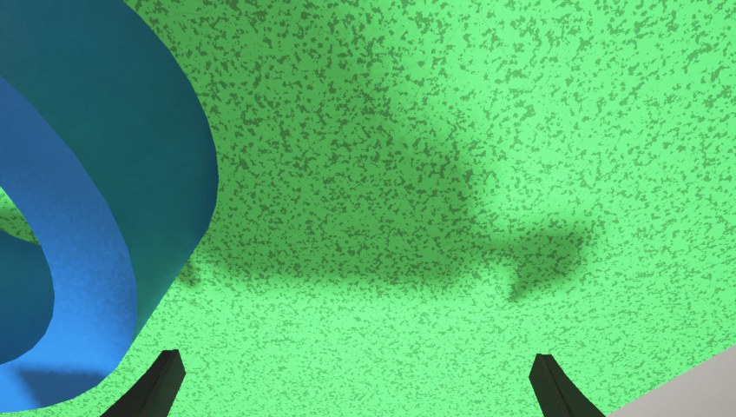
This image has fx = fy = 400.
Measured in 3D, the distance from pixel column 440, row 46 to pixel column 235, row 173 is 68 millimeters.
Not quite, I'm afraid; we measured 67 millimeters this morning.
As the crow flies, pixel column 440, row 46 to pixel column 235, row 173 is 67 millimeters.
